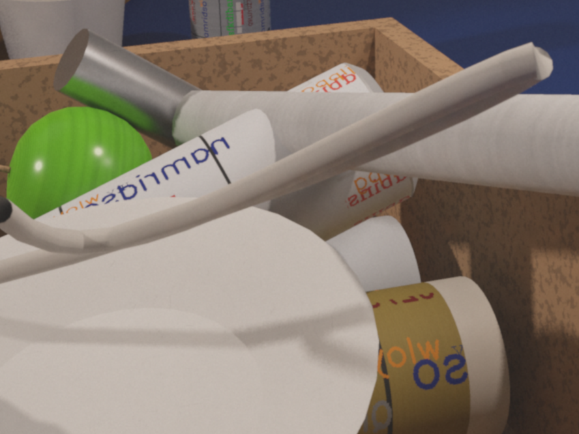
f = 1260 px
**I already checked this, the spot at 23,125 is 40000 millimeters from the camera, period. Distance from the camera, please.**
40000 millimeters can't be right. It looks like about 545 millimeters.

